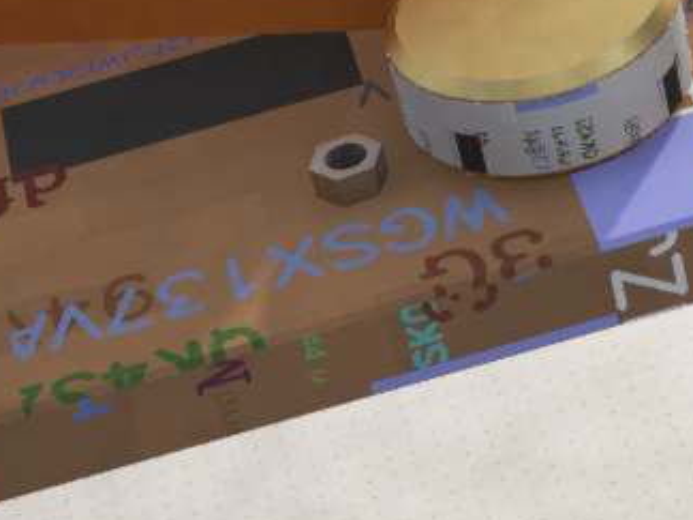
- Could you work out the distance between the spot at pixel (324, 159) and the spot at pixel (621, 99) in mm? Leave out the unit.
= 88
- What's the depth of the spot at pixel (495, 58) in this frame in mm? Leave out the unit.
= 945
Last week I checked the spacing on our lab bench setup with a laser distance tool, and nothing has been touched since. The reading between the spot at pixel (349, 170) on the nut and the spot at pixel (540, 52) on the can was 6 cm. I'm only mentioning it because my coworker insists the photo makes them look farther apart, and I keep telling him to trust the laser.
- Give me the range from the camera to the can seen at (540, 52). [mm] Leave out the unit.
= 875
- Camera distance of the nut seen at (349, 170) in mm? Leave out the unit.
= 892
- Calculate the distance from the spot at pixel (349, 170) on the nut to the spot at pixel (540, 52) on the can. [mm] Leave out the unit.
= 60
